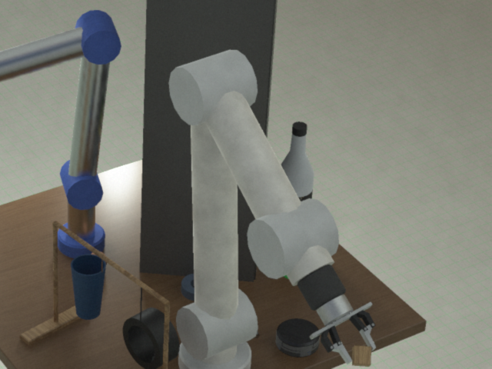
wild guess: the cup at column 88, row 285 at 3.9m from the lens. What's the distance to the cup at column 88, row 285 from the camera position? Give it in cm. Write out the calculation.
Physical size ≈ 5.6 cm
Edge pixels: (73, 287), (103, 287)
Apparent size = 103 − 73 = 30 px
Focal length ≈ 1760 px
Depth = focal length × physical size ÷ apparent size = 1760 × 5.6 ÷ 30 = 328.5 cm
